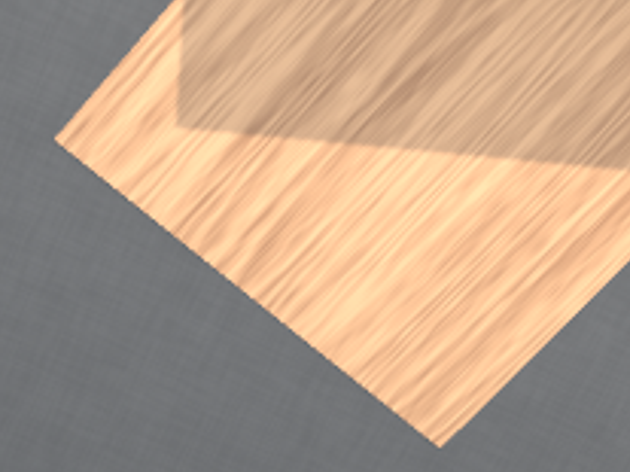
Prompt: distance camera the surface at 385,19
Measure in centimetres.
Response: 47

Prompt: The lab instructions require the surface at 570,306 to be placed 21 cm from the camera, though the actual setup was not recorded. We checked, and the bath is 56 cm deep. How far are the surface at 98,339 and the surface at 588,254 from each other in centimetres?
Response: 20

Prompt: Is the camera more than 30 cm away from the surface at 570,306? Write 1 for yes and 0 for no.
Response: 1

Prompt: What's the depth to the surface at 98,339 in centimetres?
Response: 52

